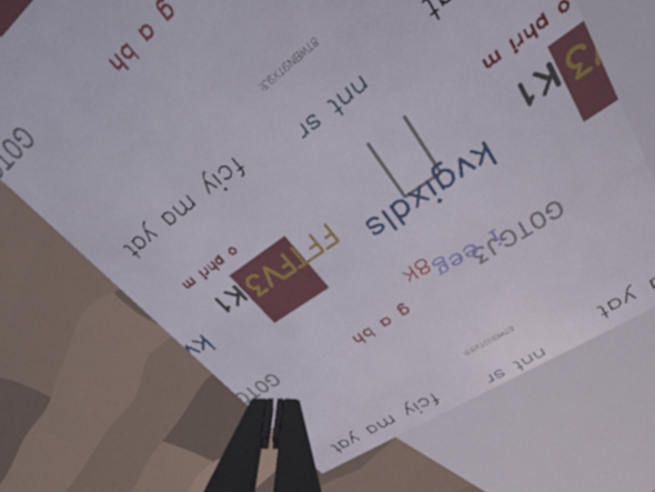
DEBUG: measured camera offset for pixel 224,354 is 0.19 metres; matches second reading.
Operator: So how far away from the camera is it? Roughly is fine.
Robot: 0.19 metres
